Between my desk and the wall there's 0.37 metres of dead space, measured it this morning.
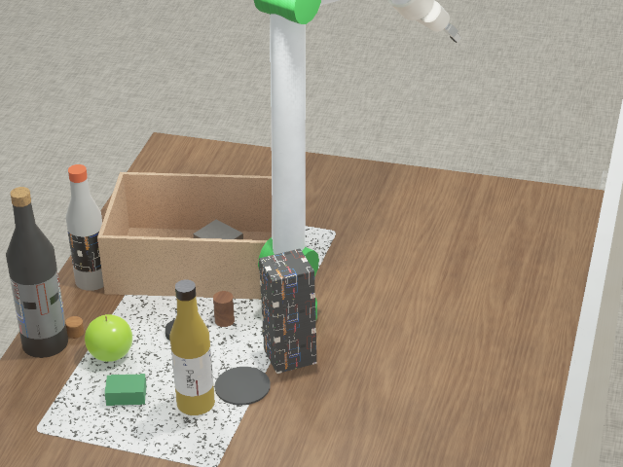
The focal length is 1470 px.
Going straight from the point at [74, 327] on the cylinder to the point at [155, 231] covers 0.32 metres.
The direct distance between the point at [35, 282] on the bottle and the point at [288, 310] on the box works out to 0.4 metres.
